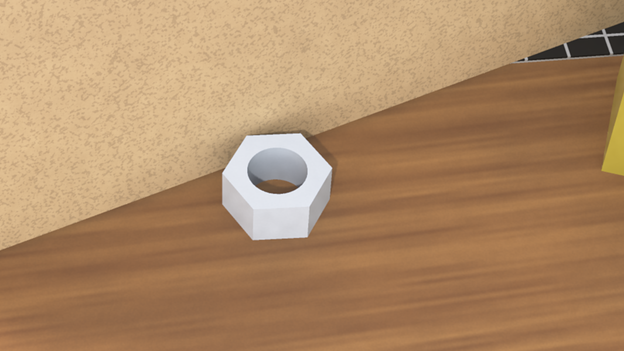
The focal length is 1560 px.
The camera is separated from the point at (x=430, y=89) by 0.57 m.
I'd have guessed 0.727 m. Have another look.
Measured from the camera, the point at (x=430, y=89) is 0.57 m away.
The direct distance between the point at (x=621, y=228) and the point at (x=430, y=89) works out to 0.087 m.
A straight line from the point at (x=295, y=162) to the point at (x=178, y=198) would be 0.042 m long.
